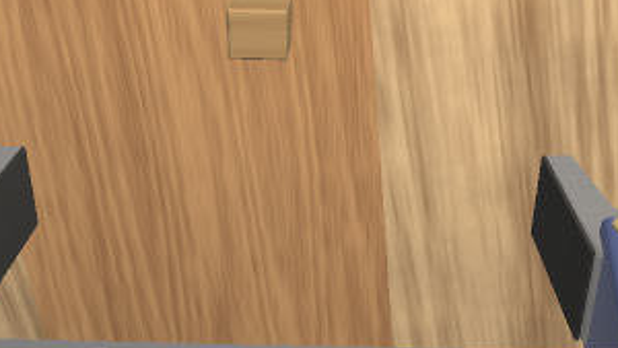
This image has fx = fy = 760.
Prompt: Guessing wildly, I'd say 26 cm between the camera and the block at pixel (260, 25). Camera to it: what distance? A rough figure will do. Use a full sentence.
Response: The range from the camera to the block at pixel (260, 25) is 35 cm.

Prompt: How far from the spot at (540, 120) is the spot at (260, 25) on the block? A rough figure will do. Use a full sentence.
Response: The straight-line distance between the spot at (260, 25) on the block and the spot at (540, 120) is 16 cm.

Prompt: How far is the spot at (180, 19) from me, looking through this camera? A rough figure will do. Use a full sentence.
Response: The spot at (180, 19) has a depth from the camera of 38 cm.

